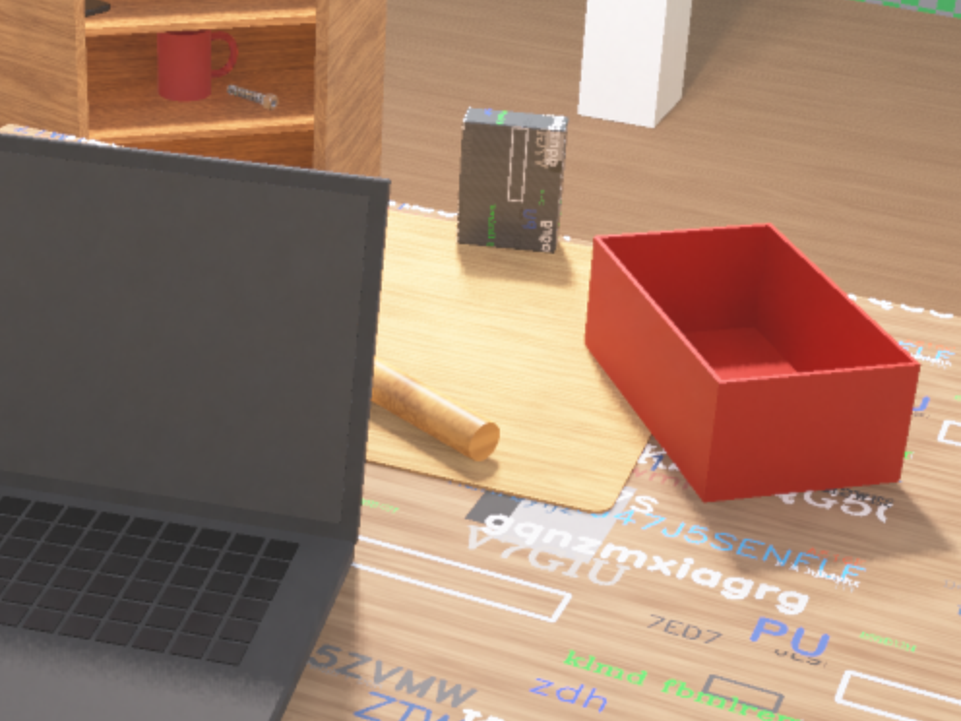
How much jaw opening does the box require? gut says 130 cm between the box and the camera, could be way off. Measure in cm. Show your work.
Distance ~ 137.8 cm
Edge pixels: (460, 176), (562, 185)
Size in pixels = sqrt((562 - 460)**2 + (185 - 176)**2) = 102 px
Focal length ~ 1940 px
Physical size = distance * size in pixels / focal length = 137.8 * 102 / 1940 = 7.2 cm
